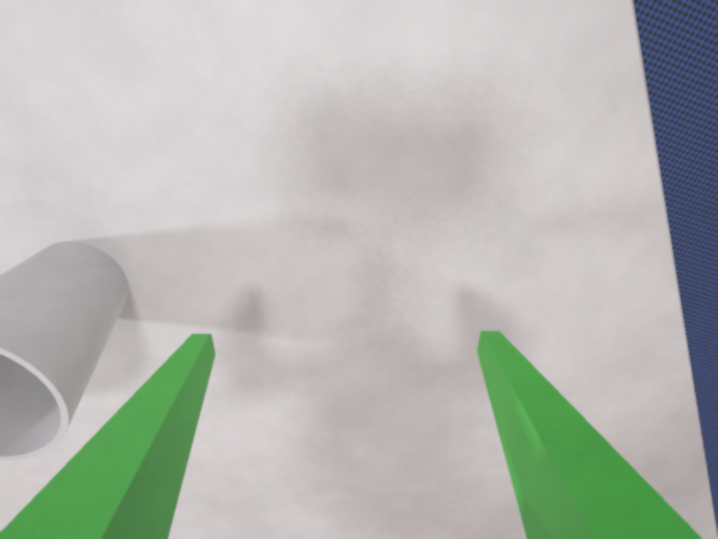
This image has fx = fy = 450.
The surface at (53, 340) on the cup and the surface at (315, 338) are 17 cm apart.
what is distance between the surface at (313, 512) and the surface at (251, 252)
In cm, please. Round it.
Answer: 31 cm
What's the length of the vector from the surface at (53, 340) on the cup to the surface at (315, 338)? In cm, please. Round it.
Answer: 17 cm
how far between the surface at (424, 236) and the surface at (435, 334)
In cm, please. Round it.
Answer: 9 cm
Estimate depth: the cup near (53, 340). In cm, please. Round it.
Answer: 22 cm
